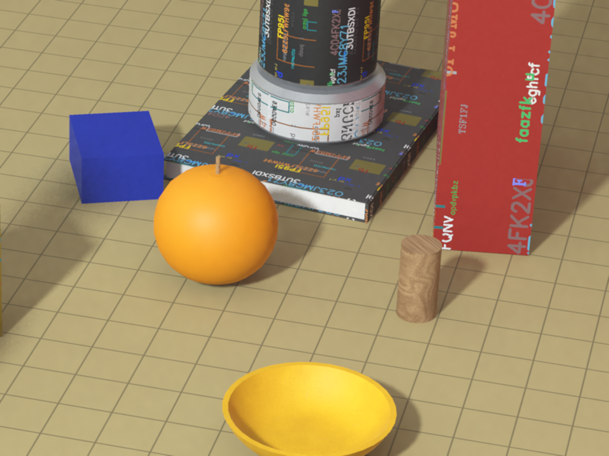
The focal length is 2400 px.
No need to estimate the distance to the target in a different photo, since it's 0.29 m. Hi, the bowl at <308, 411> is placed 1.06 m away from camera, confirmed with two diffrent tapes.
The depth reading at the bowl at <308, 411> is 1.06 m.
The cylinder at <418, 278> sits 1.13 m from the camera.
